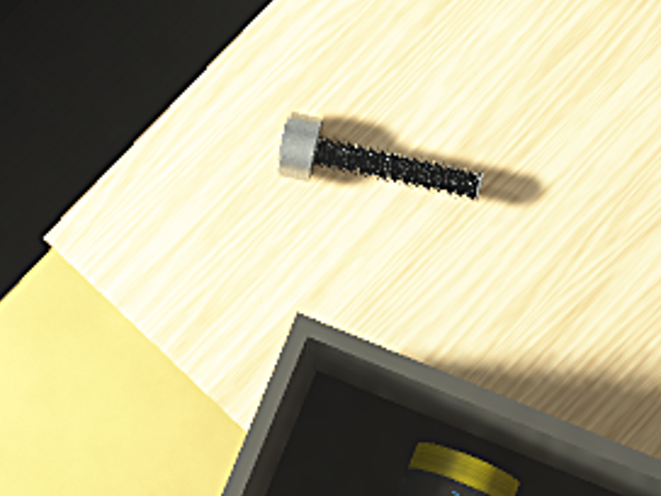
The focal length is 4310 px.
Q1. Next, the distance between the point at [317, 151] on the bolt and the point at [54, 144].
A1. Just about 0.95 m.

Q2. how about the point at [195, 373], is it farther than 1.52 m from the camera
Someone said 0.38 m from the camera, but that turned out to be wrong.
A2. yes

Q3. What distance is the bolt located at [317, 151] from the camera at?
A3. It's roughly 2.47 m from the lens.

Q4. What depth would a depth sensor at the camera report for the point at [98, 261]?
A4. I'd say 2.49 m.

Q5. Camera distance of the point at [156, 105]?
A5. Close to 3.4 m.

